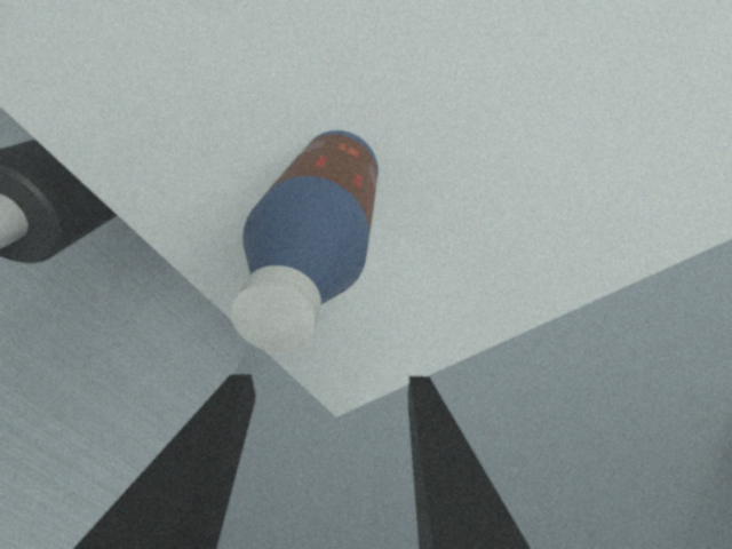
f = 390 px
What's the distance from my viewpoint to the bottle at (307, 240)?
Along the camera's viewing axis, the bottle at (307, 240) is 156 millimetres out.

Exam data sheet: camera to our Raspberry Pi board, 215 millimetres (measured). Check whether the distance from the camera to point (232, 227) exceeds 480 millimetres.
Nope

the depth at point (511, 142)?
The depth at point (511, 142) is 275 millimetres.

